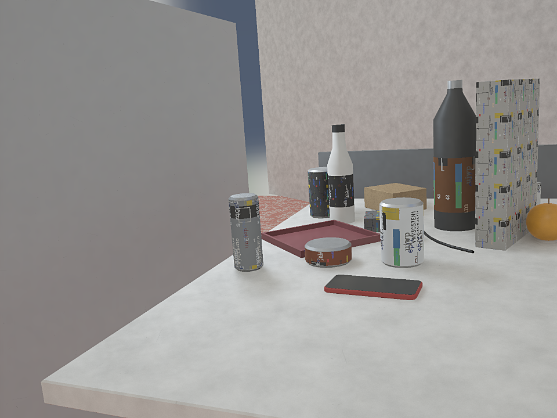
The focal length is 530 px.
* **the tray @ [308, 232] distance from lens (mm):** 1181
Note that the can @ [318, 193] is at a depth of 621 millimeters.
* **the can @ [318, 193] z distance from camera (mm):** 621
